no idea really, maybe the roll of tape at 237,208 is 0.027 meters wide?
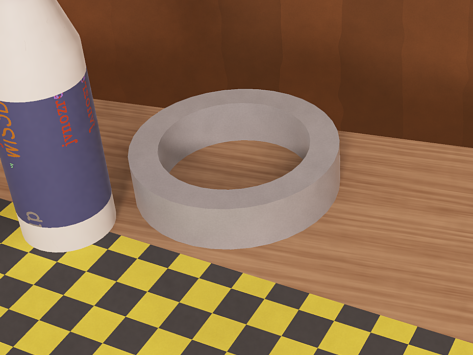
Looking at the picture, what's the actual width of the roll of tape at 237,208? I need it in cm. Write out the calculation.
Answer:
Distance from the camera ≈ 42.8 cm
Edges: (132, 177), (339, 160)
Apparent span = sqrt((339 - 132)^2 + (177 - 160)^2) = 208 px
Focal length ≈ 890 px
Physical span = distance from the camera * apparent span / focal length = 42.8 * 208 / 890 = 10.0 cm
